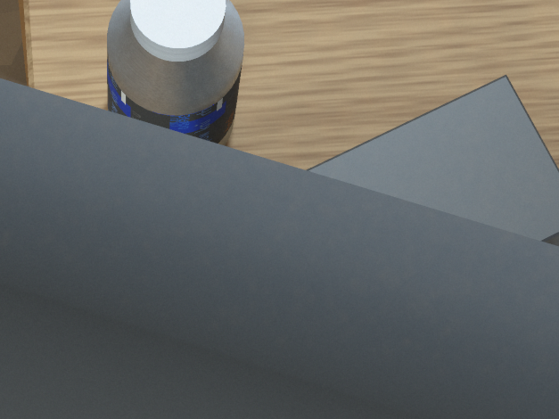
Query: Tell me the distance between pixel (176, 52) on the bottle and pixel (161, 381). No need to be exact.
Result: 40 cm.
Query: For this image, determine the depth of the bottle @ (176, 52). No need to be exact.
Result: 86 cm.
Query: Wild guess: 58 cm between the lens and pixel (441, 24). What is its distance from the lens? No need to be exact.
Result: 98 cm.
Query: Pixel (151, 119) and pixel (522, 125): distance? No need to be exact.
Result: 12 cm.
